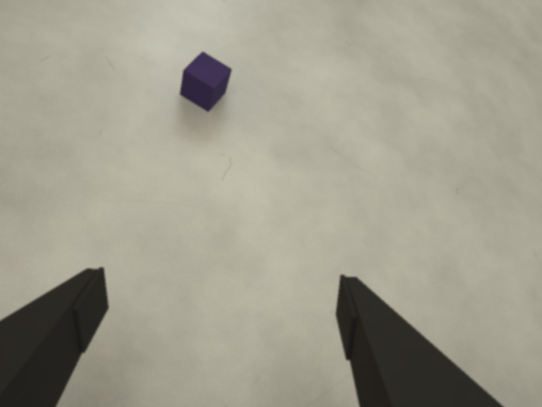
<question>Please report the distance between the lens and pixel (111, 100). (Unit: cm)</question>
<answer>25 centimetres</answer>
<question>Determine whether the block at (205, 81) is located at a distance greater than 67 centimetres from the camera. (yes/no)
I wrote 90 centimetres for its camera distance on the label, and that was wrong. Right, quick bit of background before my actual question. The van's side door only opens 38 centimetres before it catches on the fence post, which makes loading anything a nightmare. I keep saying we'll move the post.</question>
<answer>No</answer>
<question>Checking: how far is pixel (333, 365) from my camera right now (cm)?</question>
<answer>21 centimetres</answer>
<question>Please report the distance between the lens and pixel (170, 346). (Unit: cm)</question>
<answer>20 centimetres</answer>
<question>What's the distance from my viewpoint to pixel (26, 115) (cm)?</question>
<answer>23 centimetres</answer>
